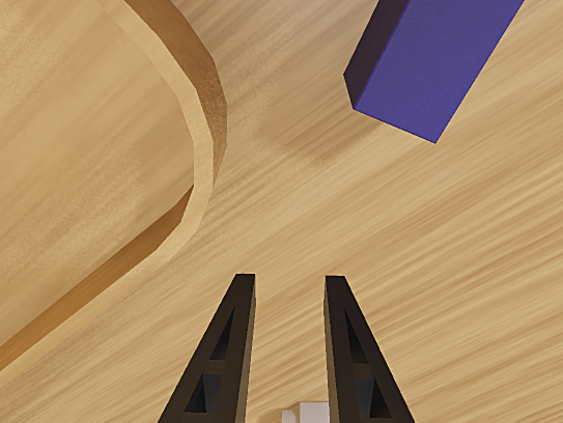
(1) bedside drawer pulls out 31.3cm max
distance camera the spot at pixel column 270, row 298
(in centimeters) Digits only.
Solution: 22.8
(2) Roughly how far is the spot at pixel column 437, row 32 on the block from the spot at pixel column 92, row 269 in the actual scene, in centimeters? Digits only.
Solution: 16.7
